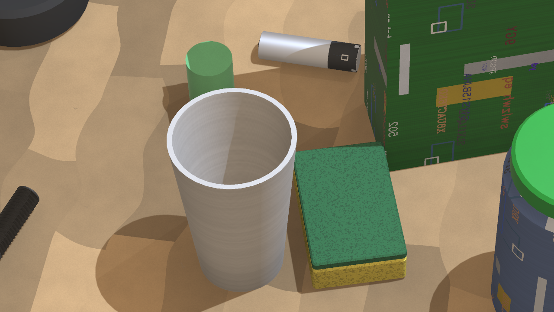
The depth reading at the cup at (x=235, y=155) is 1.077 metres.
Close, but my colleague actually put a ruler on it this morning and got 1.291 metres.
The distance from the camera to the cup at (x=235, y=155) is 1.291 metres.
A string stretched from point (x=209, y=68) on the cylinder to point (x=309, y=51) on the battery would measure 0.092 metres.
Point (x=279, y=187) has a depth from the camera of 1.22 metres.
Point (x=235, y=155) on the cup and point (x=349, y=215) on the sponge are 0.093 metres apart.
